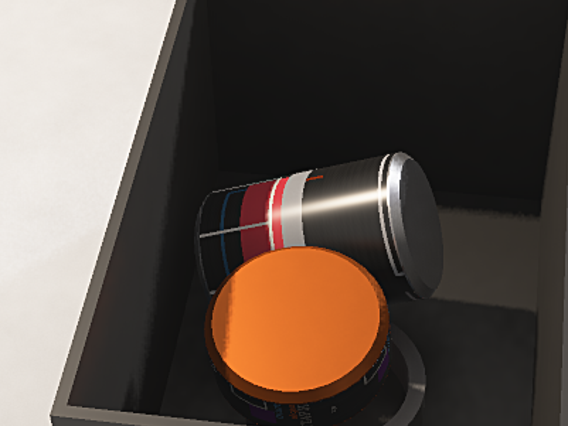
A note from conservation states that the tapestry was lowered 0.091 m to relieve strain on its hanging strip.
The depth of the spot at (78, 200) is 0.911 m.
